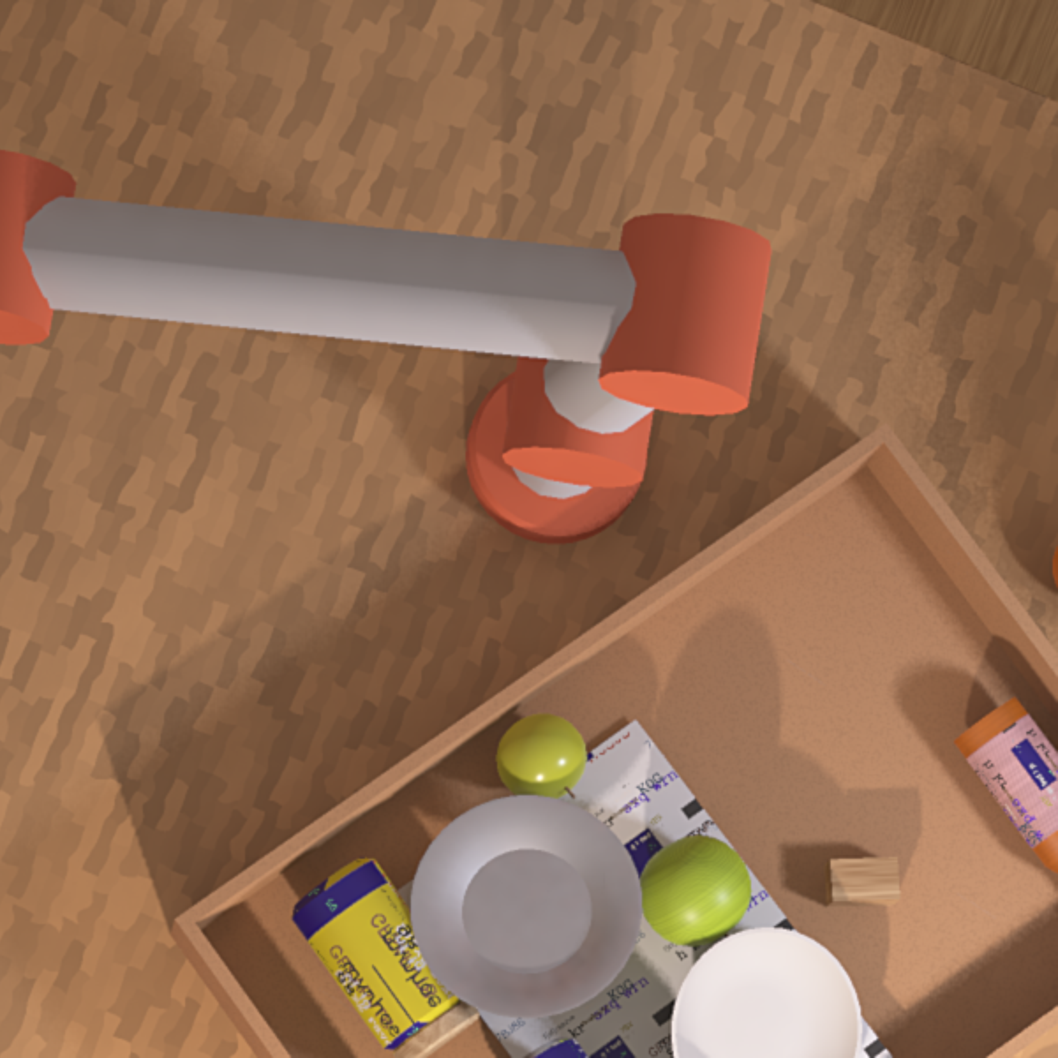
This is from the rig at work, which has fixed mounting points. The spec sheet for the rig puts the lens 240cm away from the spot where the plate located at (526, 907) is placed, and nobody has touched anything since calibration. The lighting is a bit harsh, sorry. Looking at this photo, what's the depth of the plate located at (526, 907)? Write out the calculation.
Distance ≈ 240.0 cm (your figure)
So the depth is 240.0 cm.
